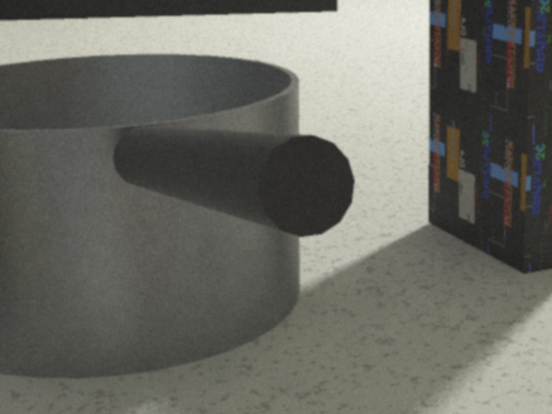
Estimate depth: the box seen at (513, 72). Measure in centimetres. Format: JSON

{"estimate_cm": 48.6}

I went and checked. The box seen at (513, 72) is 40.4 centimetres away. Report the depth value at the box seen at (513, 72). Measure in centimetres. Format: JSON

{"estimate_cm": 40.4}

